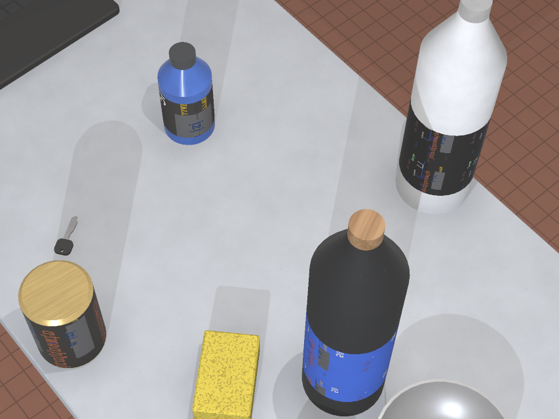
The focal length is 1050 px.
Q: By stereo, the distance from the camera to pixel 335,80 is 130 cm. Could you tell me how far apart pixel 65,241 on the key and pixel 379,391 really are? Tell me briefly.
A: 38.5 cm
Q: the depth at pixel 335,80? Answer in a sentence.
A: That's 130 cm.
